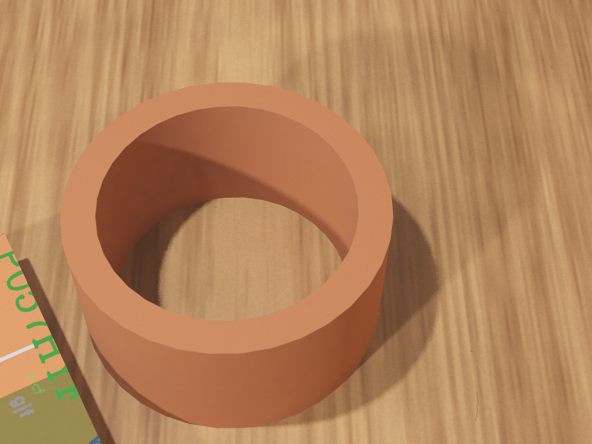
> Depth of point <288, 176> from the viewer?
It's about 352mm away.
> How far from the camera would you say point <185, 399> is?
308mm from the camera.
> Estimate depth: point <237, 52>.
Somewhere near 409mm.
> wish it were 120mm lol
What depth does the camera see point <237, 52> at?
409mm, roughly.
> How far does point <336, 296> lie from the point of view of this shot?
I'd estimate 292mm.
